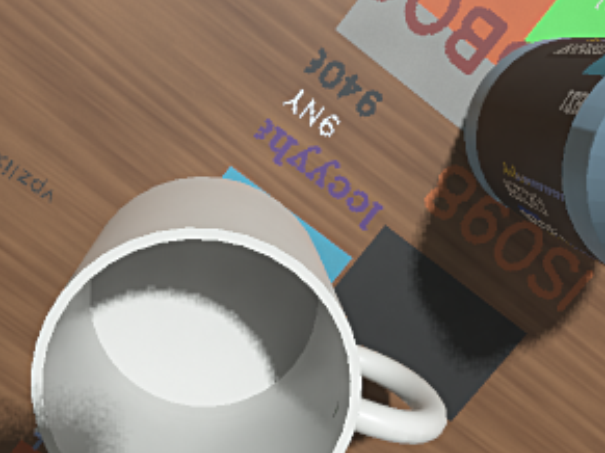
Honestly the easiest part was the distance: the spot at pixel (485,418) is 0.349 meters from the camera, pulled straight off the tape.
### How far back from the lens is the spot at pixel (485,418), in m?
0.349 meters

